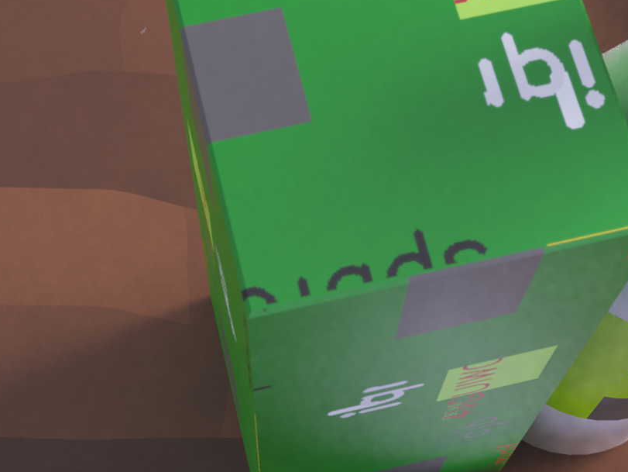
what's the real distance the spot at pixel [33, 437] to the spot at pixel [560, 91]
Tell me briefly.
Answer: Just about 229 mm.
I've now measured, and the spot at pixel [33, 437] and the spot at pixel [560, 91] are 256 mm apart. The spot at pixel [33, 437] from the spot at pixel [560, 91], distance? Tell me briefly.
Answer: It comes to 256 mm.
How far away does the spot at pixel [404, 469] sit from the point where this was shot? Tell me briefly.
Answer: The camera is 380 mm from the spot at pixel [404, 469].
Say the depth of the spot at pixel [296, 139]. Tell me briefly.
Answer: It's 241 mm away.
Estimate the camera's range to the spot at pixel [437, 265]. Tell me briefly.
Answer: 233 mm.
